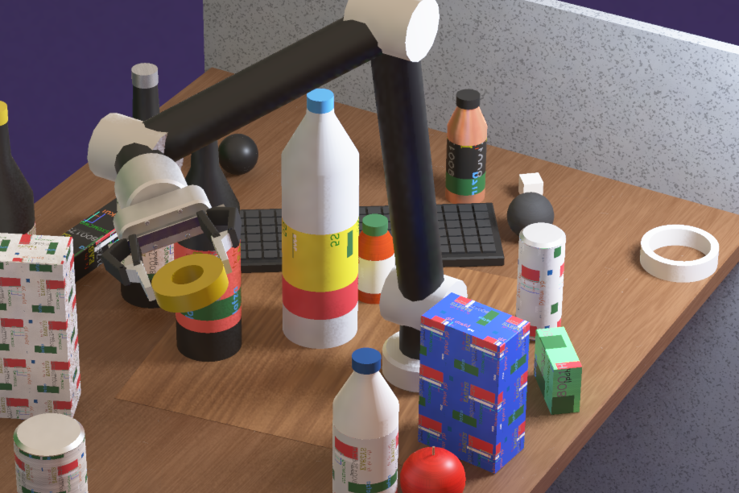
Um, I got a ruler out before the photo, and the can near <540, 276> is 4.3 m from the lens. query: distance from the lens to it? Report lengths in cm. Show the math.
Distance ≈ 430.0 cm (your figure)
Answer: 430.0 cm
